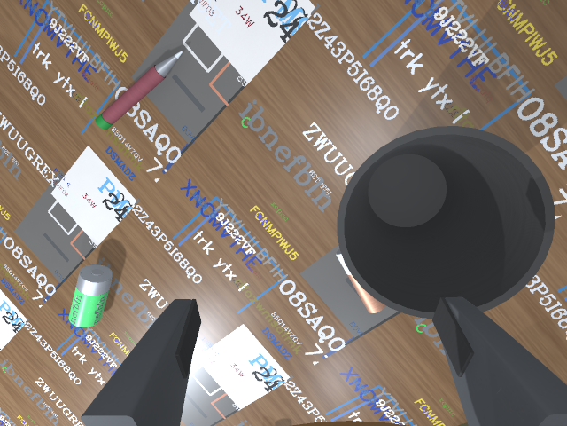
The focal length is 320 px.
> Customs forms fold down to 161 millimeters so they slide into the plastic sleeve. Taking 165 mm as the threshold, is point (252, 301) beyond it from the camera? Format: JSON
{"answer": true}
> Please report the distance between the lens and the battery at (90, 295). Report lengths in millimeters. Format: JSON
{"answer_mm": 270}
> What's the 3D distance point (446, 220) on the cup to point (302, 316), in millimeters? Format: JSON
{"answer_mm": 130}
